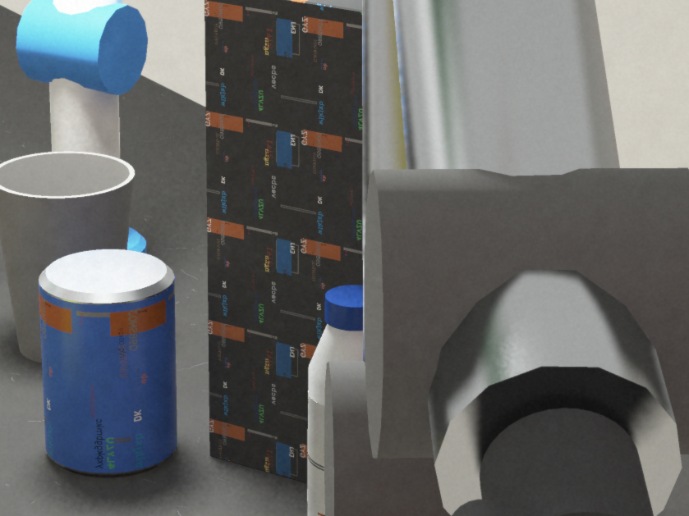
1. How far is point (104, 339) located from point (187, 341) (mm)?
214
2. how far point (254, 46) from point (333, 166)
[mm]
74
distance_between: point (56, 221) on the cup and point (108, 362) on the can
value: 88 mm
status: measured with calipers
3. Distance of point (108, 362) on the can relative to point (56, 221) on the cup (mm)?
88
